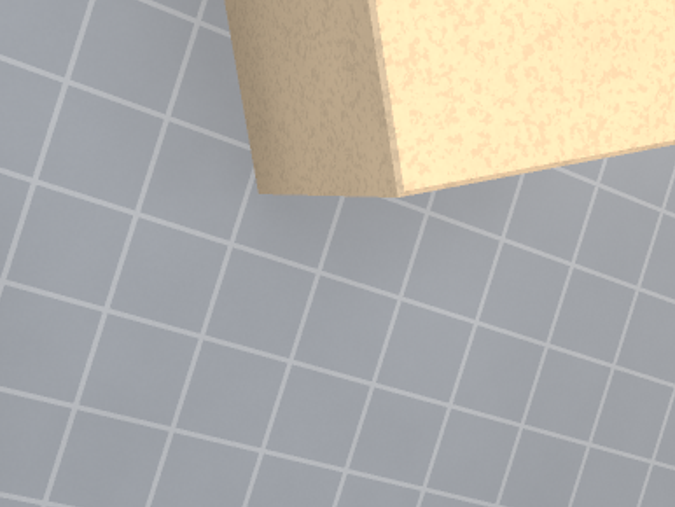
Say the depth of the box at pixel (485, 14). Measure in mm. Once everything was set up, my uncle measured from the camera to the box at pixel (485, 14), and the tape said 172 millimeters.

172 millimeters.

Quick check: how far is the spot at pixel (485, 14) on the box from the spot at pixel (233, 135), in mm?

Around 115 millimeters.

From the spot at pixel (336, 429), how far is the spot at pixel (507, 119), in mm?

Around 143 millimeters.

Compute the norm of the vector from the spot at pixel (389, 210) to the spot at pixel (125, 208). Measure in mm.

Around 83 millimeters.

